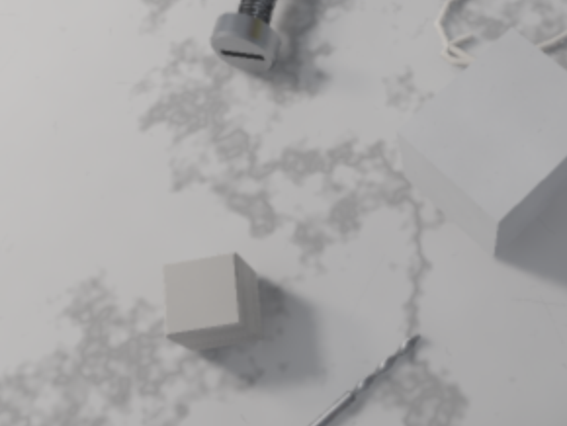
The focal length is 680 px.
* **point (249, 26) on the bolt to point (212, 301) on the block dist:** 12.6 cm
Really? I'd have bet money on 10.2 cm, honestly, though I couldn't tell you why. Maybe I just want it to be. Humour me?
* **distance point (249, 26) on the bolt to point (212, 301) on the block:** 12.6 cm
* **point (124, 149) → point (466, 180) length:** 17 cm
